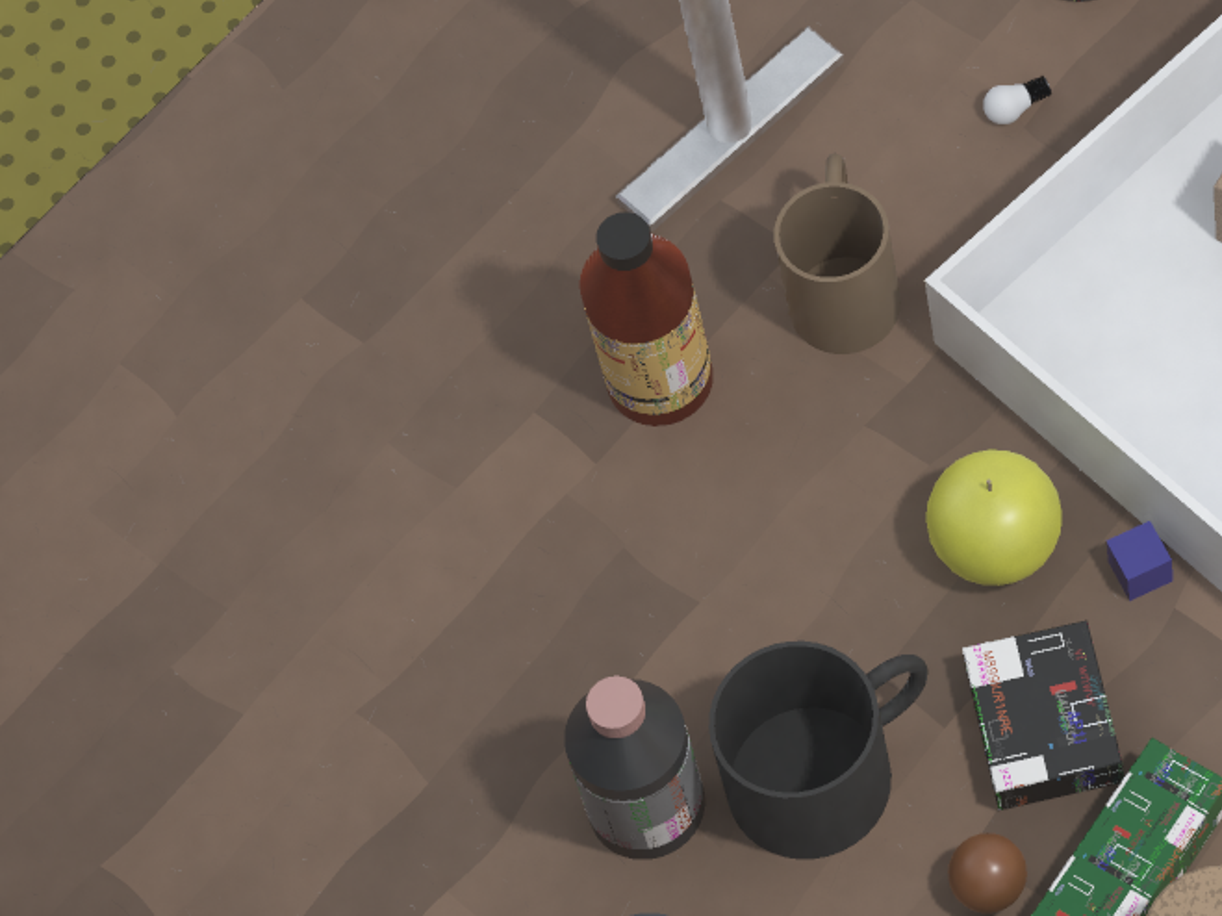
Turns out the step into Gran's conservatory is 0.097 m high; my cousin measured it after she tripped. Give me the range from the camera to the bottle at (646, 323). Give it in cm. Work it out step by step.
True size ≈ 6.0 cm
Opposite edges: (592, 331), (696, 305)
Apparent size = √((696 - 592)² + (331 - 305)²) = 107 px
Focal length ≈ 4910 px
Distance from the camera = focal length · true size / apparent size = 4910 · 6.0 / 107 = 275.3 cm
